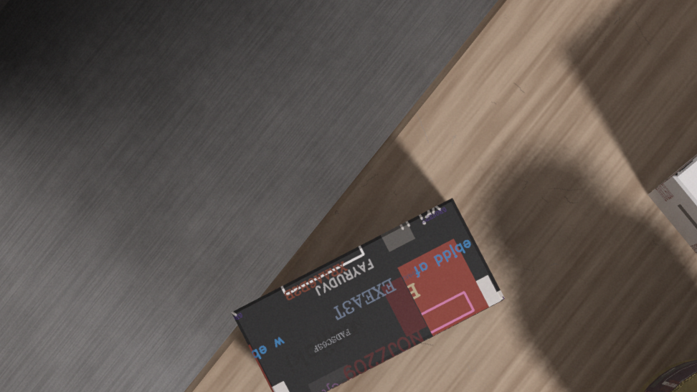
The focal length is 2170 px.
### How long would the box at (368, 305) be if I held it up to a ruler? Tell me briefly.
The longest visible dimension of the box at (368, 305) is 61mm.

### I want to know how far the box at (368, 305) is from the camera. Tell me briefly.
The scene depth at the box at (368, 305) is 532mm.

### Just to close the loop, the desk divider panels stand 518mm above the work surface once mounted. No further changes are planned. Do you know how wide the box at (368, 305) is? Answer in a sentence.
The physical width of the box at (368, 305) comes out to 28mm.

